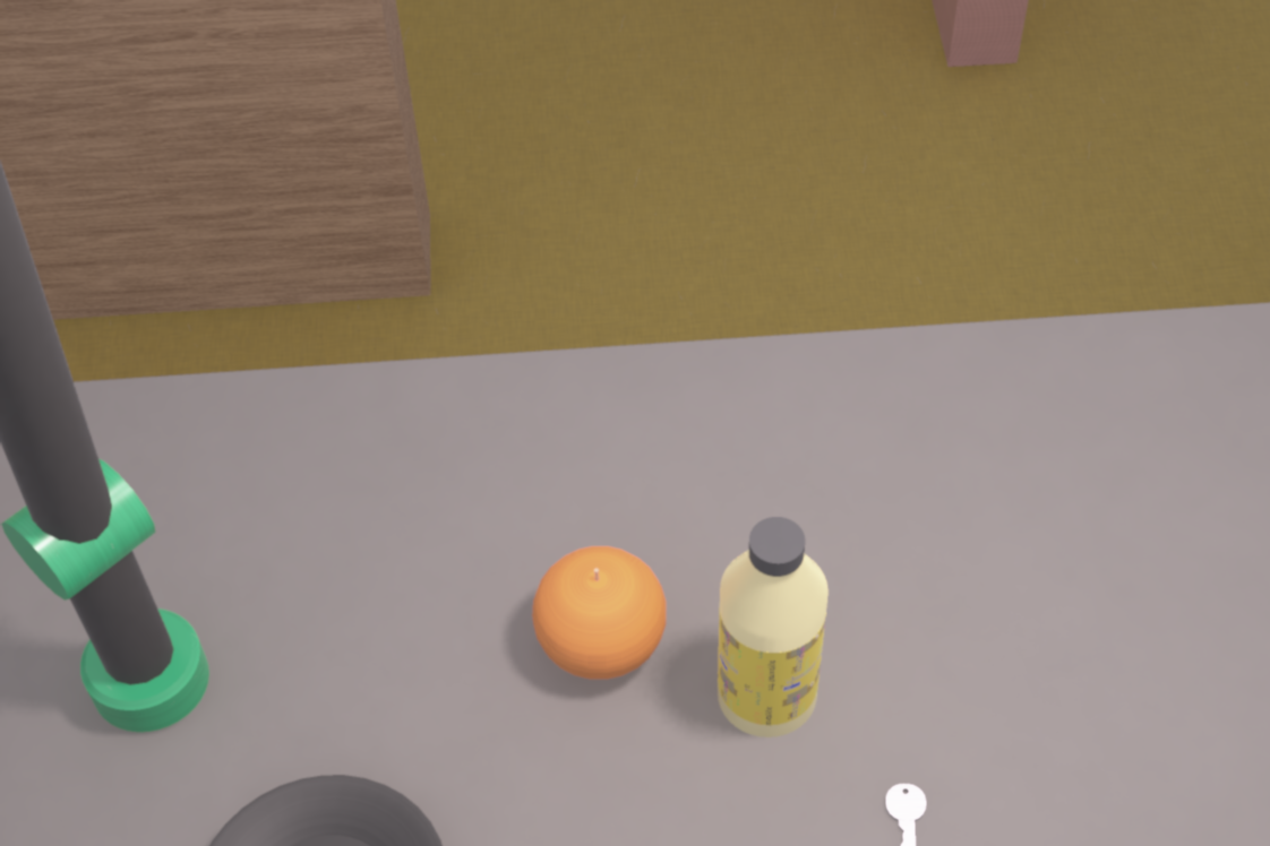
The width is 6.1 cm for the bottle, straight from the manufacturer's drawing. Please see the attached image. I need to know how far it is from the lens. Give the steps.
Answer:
True size ≈ 6.1 cm (from the question)
Endpoints: (719, 624), (823, 629)
Size in pixels = √((823 − 719)² + (629 − 624)²) = 104 px
Focal length ≈ 1890 px
Distance = focal length × true size ÷ size in pixels = 1890 × 6.1 ÷ 104 = 110.9 cm
